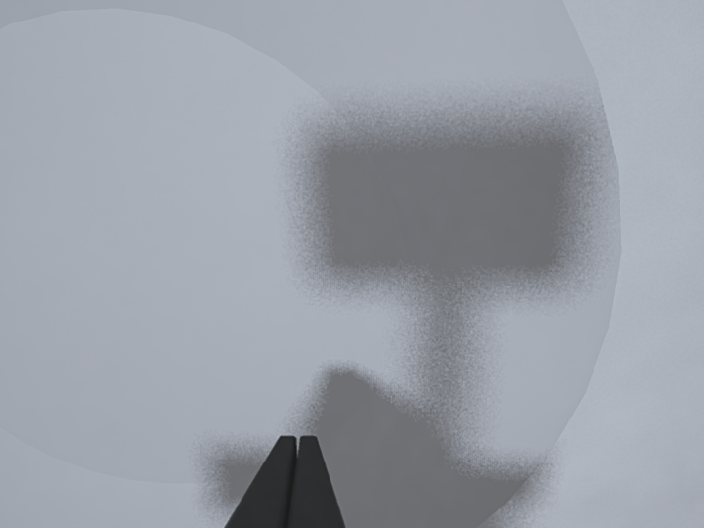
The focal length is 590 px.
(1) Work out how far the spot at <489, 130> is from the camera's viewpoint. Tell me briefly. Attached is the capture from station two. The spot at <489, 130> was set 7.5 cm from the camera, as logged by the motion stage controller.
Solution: 7.5 cm, as you mentioned.
